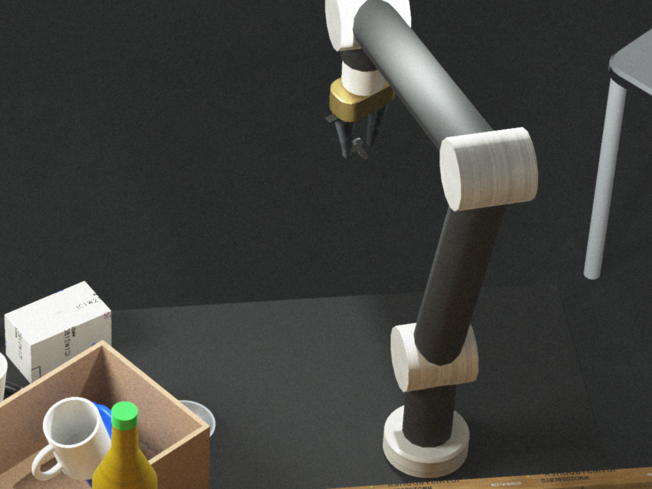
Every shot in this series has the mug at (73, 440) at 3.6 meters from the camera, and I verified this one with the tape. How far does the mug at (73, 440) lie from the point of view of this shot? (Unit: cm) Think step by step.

Depth ≈ 360.0 cm (given)
There's nothing to calculate: the depth is 360.0 cm.
